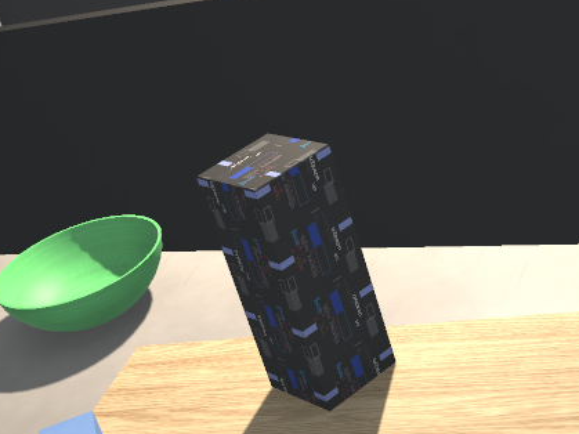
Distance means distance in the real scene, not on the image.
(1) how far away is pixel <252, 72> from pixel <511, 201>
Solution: 32.2 cm.
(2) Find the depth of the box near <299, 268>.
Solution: 92.7 cm.
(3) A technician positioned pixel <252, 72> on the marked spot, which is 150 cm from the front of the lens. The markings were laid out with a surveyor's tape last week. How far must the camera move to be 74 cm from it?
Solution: 76 cm.
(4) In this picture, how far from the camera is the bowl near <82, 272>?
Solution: 132.4 cm.
